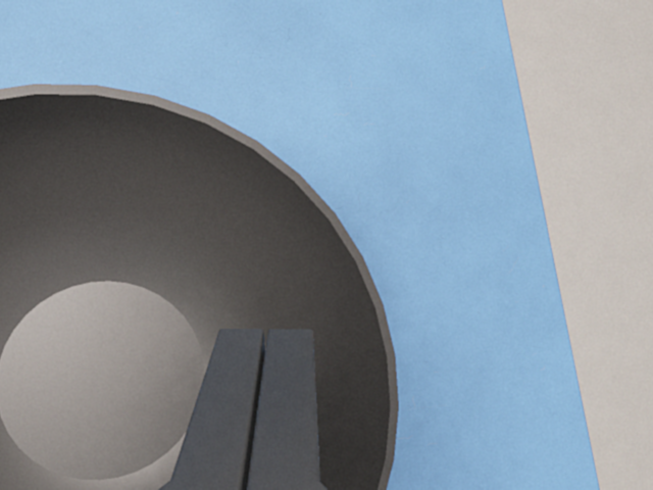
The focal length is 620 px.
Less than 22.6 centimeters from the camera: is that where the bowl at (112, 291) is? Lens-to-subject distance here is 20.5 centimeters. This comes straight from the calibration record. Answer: yes
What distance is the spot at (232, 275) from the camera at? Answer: approximately 20.5 centimeters
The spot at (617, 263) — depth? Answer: approximately 105.4 centimeters
